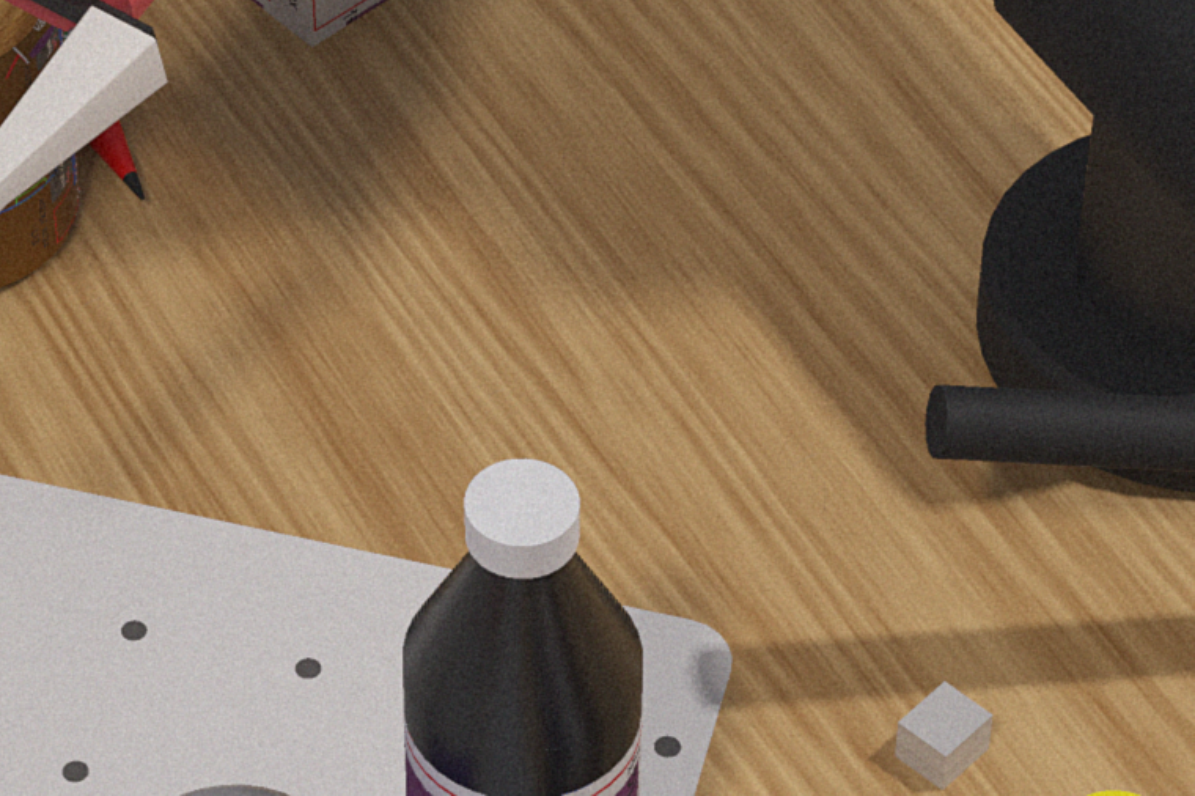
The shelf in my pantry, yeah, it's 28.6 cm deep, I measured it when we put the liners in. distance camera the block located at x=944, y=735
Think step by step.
Physical size ~ 2.7 cm
Endpoints: (911, 767), (974, 704)
Apparent size = sqrt((974 - 911)**2 + (767 - 704)**2) = 89 px
Focal length ~ 4490 px
Distance = focal length * physical size / apparent size = 4490 * 2.7 / 89 = 136.2 cm
